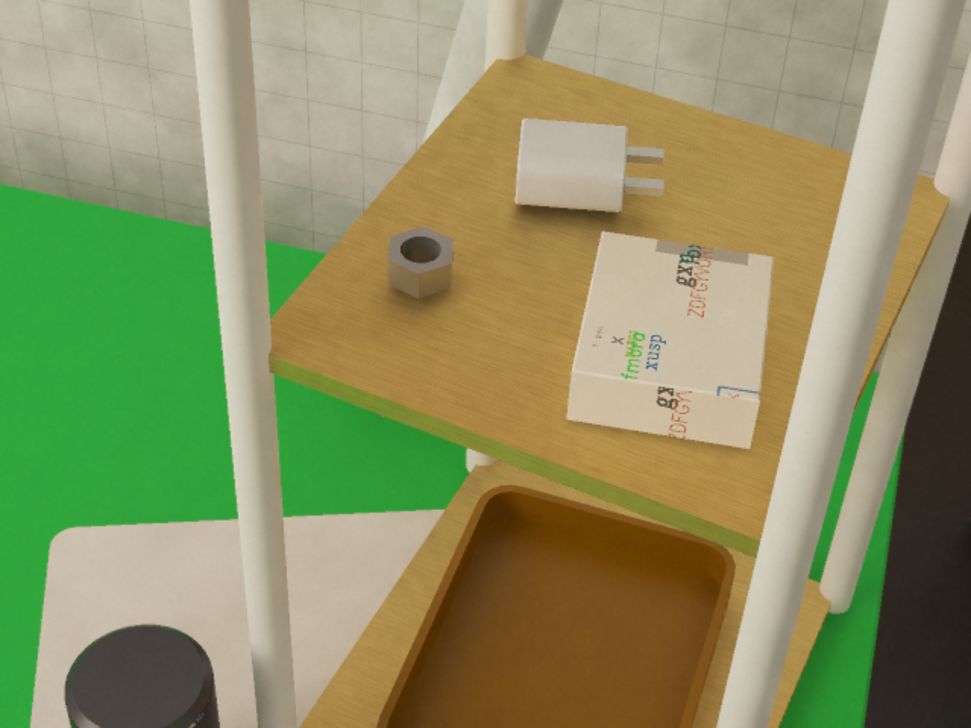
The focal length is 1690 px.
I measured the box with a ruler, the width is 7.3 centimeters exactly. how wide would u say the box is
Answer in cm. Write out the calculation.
Actual size ≈ 7.3 cm (your figure)
There's nothing to calculate: the width is 7.3 cm.
